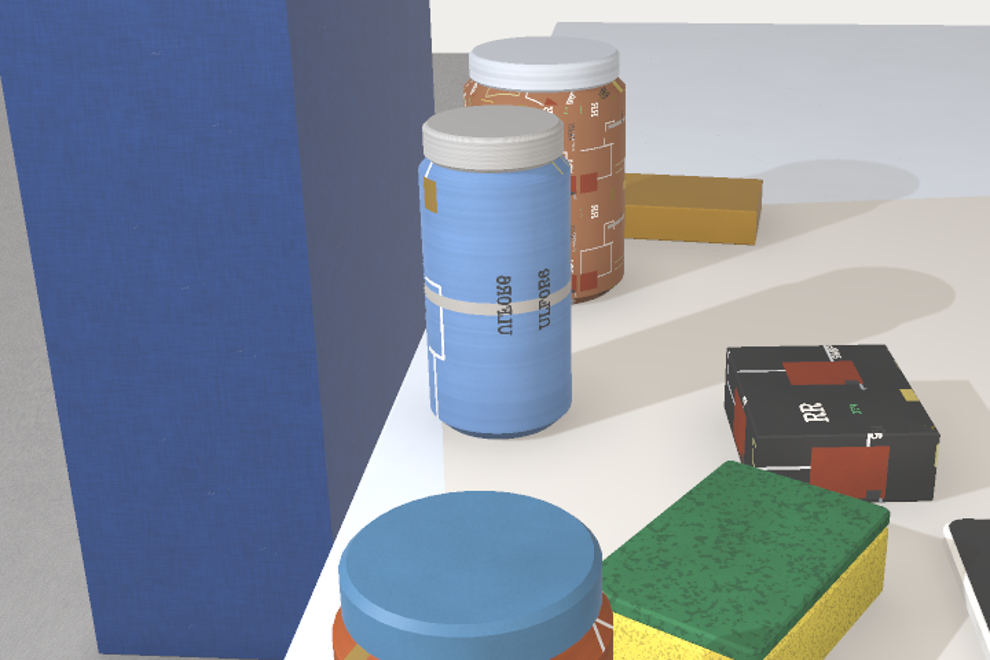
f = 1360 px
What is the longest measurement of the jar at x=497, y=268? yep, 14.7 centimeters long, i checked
14.7 centimeters, as you mentioned.
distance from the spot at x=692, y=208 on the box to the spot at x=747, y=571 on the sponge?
43 centimeters
